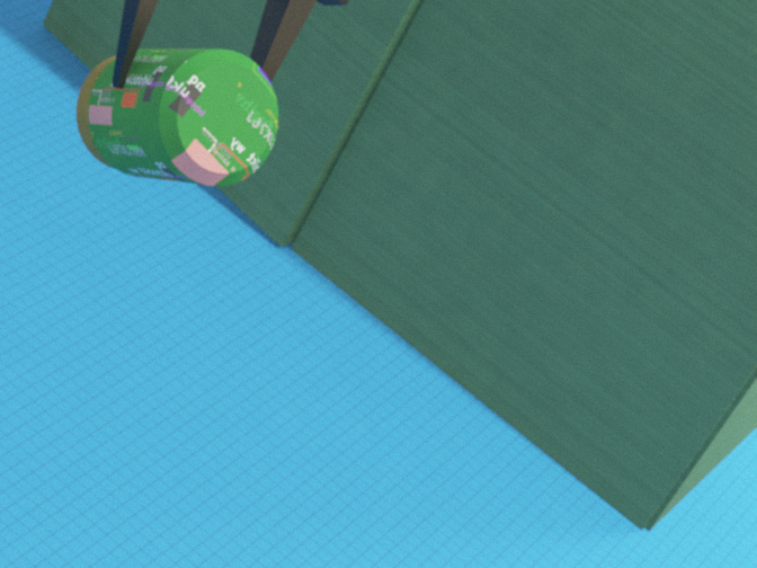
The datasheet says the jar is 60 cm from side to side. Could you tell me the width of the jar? Roughly 60 mm. The 60 cm figure must have the wrong number or unit.
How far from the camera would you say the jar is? approx. 1012 mm
